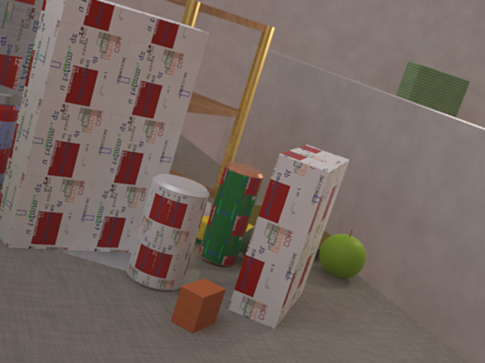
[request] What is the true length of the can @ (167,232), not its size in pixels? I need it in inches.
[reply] 5.2 inches.
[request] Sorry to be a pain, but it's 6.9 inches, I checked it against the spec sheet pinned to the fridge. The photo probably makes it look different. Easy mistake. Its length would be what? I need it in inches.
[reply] 6.9 inches.
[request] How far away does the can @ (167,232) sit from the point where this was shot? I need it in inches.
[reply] 40.7 inches.
